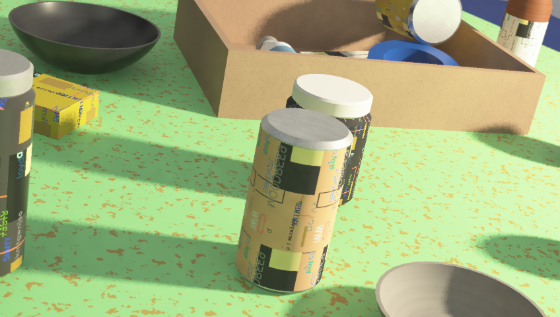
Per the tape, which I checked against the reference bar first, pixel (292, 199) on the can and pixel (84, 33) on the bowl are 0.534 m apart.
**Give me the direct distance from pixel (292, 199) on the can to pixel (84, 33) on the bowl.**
I get 0.534 m.

